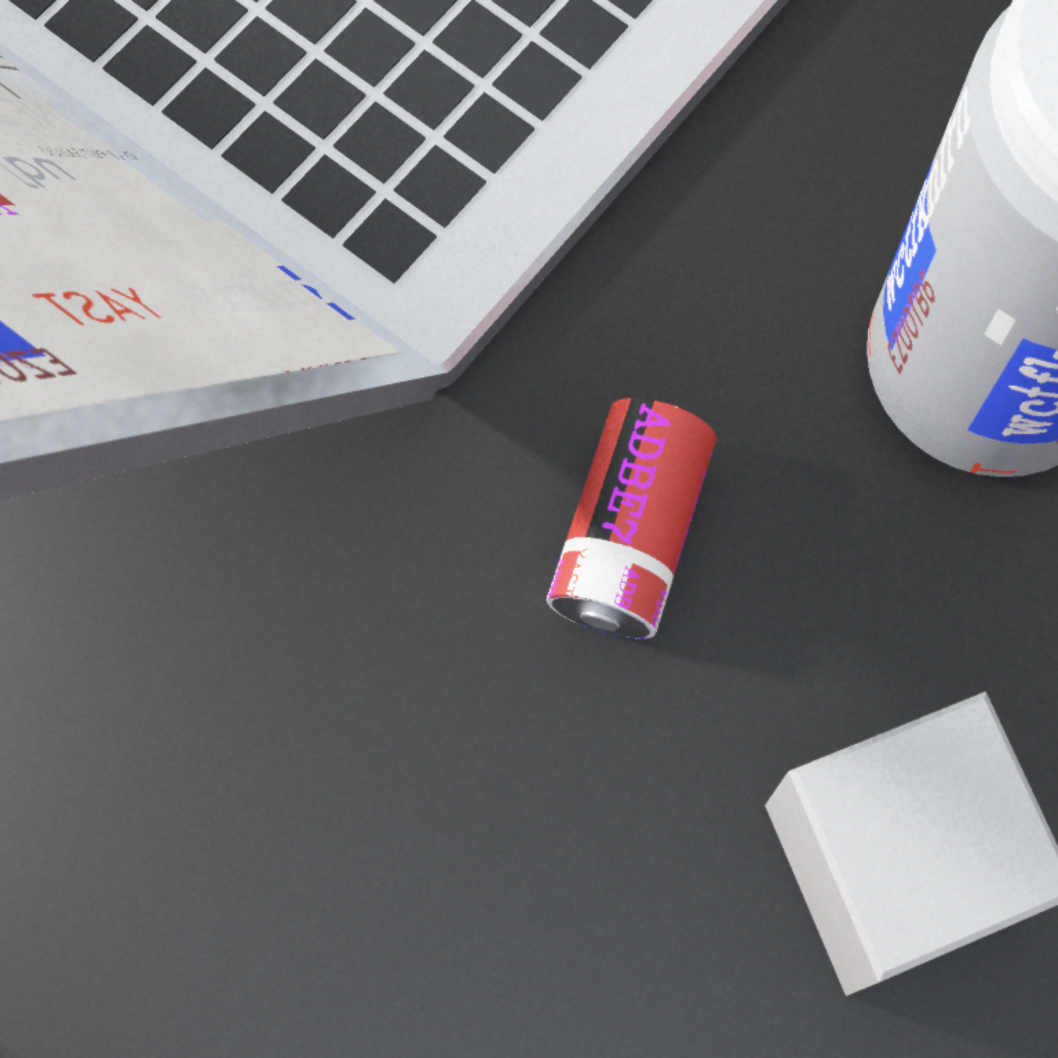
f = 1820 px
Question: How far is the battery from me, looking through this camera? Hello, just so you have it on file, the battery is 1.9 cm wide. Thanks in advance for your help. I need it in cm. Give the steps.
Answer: True size ≈ 1.9 cm (given)
Endpoints: (580, 499), (685, 535)
Size in the image = sqrt((685 - 580)^2 + (535 - 499)^2) = 111 px
Depth = focal length * true size / size in the image = 1820 * 1.9 / 111 = 31.2 cm
